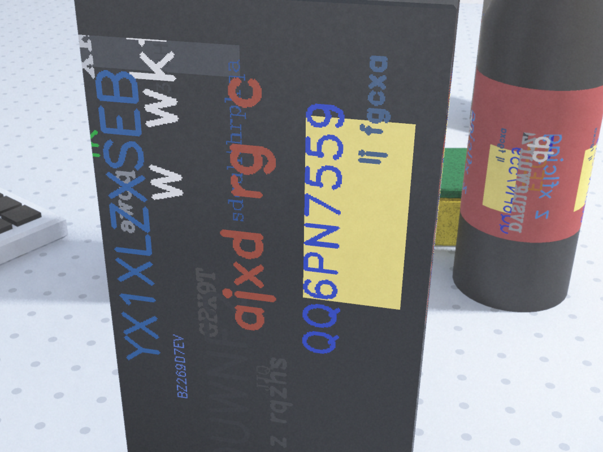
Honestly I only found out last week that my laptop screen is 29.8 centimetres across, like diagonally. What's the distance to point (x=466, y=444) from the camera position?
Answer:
around 31.3 centimetres
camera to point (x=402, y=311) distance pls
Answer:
around 20.9 centimetres
